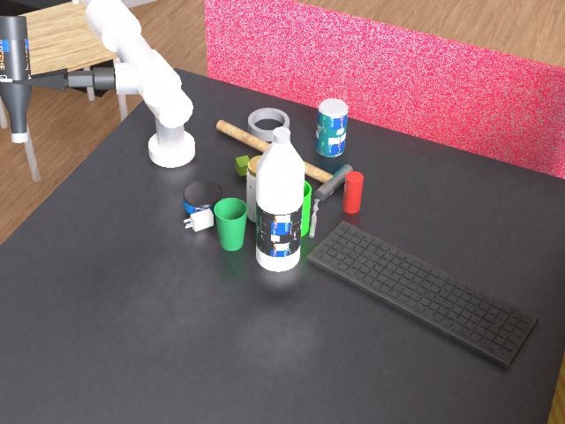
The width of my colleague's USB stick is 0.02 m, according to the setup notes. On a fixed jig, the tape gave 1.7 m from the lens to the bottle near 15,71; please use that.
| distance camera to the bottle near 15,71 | 1.7 m |
